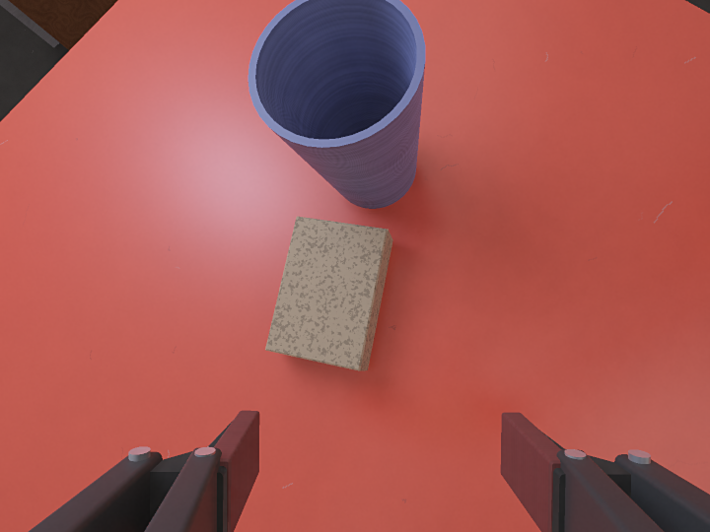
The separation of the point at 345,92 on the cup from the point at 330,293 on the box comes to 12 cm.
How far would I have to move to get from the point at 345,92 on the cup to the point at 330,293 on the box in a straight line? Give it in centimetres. 12
